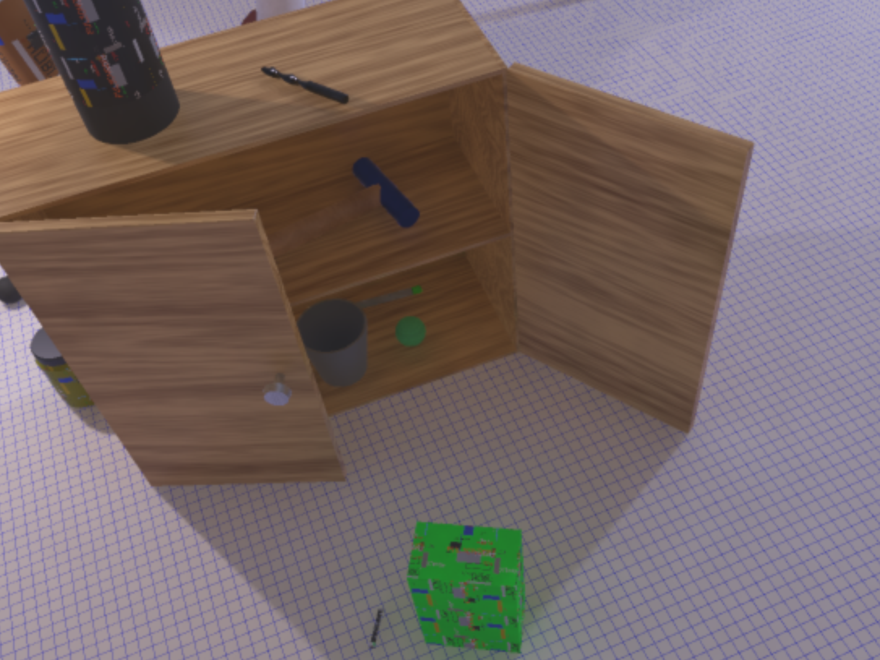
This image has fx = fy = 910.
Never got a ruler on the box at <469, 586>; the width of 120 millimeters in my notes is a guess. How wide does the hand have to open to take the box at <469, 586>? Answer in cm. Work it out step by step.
Depth ≈ 84.3 cm
Edges: (408, 582), (524, 591)
Span in pixels = √((524 − 408)² + (591 − 582)²) = 116 px
True span = depth × span in pixels ÷ focal length = 84.3 × 116 ÷ 910 = 10.7 cm
